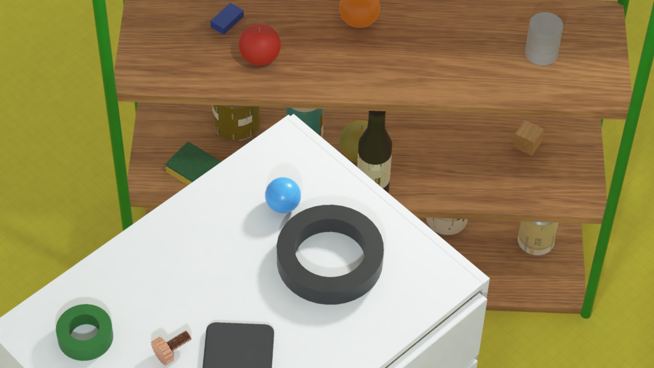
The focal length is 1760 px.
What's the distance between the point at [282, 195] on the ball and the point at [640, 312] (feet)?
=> 5.6 feet
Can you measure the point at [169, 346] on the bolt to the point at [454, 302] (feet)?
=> 1 foot
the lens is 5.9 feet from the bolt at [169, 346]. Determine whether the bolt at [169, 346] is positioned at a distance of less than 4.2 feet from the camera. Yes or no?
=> no
